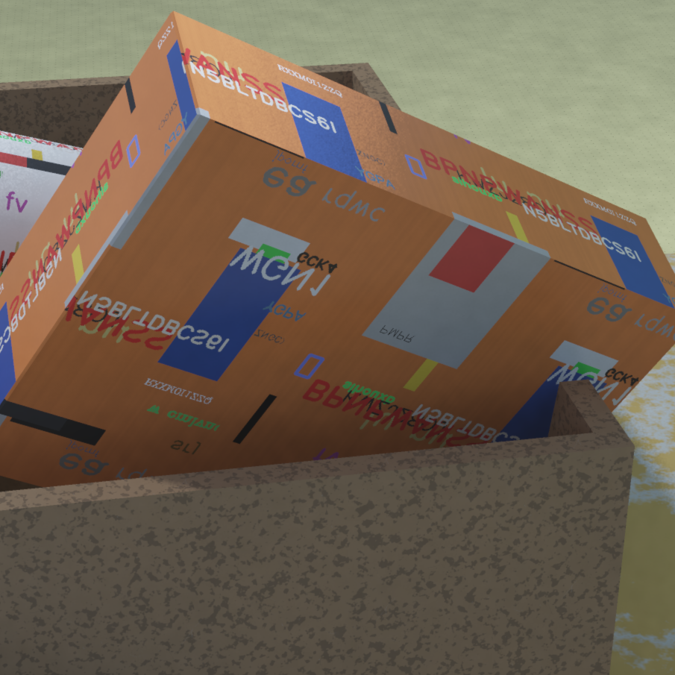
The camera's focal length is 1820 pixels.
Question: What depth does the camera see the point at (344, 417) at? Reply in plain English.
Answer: Around 655 mm.

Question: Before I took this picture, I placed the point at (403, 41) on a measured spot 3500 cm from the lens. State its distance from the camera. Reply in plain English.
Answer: I think there's been a mix-up: it looks like 3473 mm, not 3500 cm.

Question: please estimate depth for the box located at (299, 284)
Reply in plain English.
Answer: It's roughly 607 mm from the lens.

